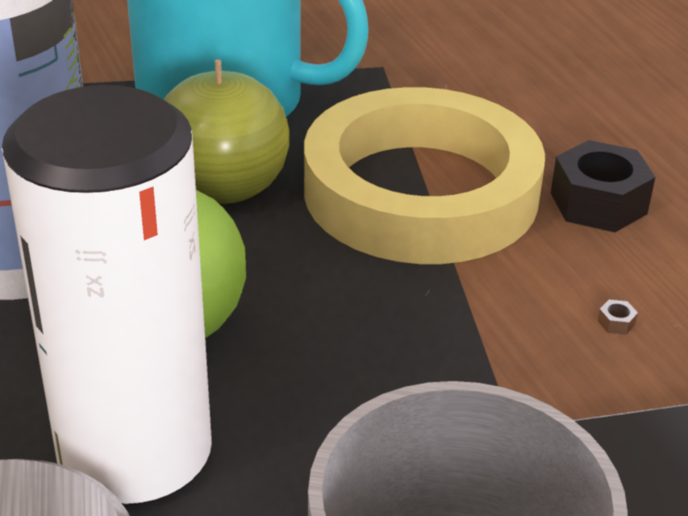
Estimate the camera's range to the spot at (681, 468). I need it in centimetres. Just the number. 41
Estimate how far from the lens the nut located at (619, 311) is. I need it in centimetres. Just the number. 49
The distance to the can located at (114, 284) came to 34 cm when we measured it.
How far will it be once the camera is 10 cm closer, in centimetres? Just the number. 24
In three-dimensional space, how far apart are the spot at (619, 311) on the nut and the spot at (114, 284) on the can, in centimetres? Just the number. 22
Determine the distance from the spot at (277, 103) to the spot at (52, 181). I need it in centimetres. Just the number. 21
